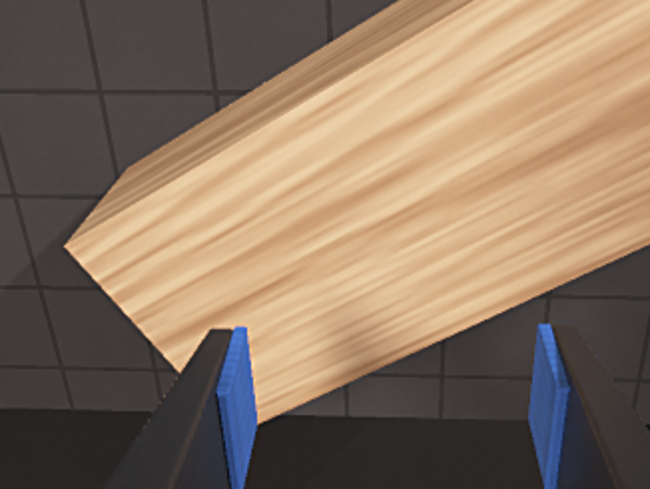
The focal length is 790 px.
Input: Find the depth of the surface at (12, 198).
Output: Approx. 188 millimeters.
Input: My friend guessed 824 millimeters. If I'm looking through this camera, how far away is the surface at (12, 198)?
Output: Approx. 188 millimeters.
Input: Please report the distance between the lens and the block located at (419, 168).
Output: Approx. 134 millimeters.
